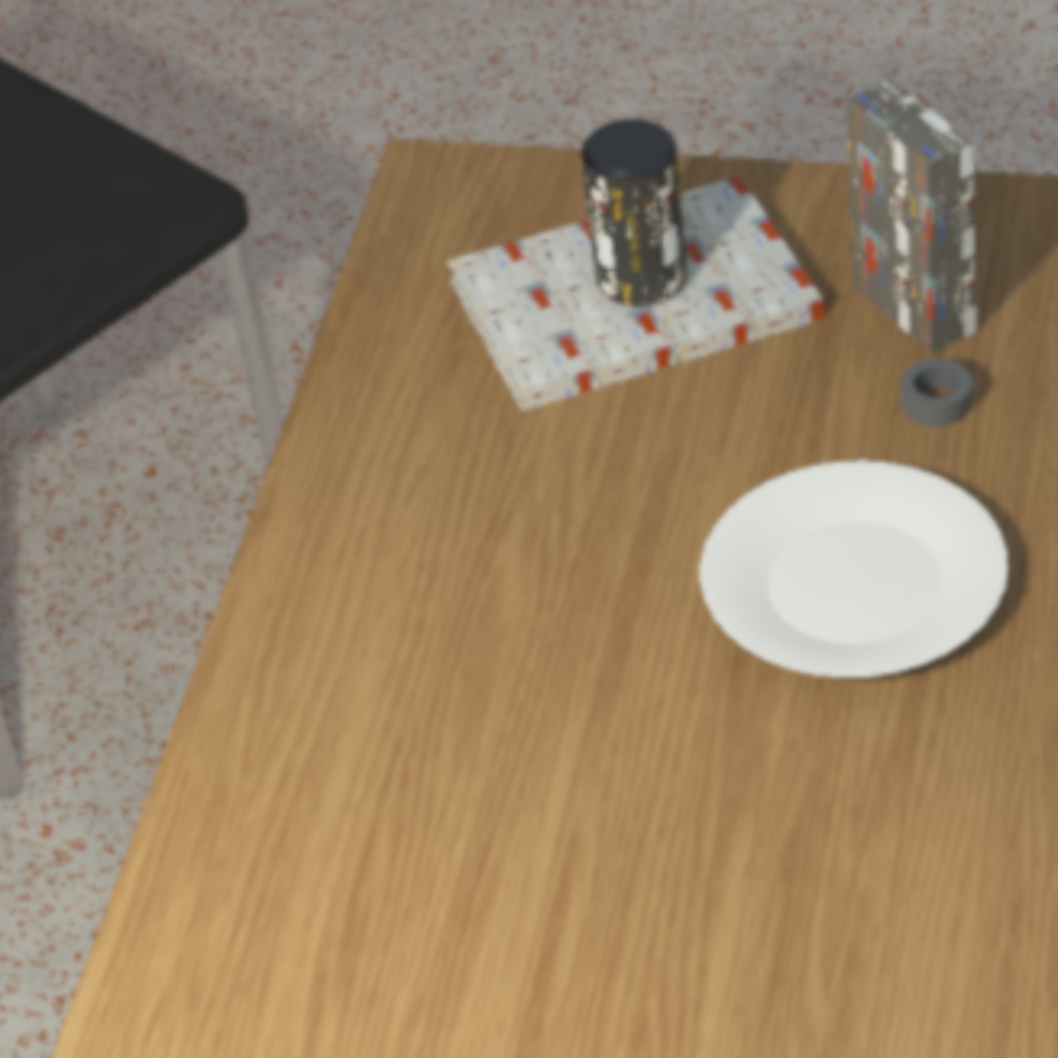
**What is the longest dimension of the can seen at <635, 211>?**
0.13 m

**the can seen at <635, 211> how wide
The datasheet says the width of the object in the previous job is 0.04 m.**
0.06 m

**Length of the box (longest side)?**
0.18 m

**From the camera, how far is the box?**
2.38 m

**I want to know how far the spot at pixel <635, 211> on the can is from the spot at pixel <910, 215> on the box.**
0.19 m

